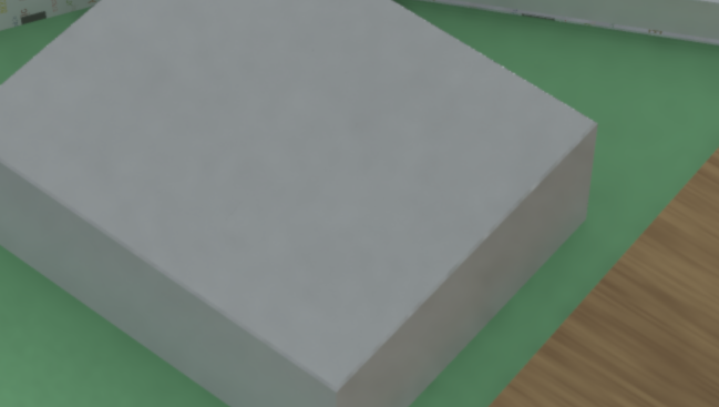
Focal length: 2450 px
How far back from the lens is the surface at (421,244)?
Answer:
70.3 centimeters.
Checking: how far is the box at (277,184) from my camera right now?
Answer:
71.6 centimeters.
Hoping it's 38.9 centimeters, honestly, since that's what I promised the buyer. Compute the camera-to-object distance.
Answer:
71.6 centimeters.
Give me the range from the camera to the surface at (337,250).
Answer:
70.2 centimeters.
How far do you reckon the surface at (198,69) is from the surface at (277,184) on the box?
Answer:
5.1 centimeters.
